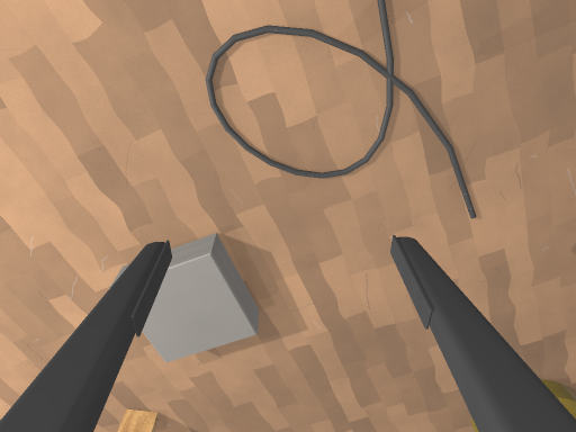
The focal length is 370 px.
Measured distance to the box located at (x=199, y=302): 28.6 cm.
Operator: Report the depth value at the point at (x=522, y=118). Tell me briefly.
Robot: Depth: 25.9 cm.
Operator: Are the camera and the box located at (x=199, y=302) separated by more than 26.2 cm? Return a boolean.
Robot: True
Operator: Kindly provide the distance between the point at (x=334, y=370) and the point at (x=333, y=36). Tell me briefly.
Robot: 29.8 cm
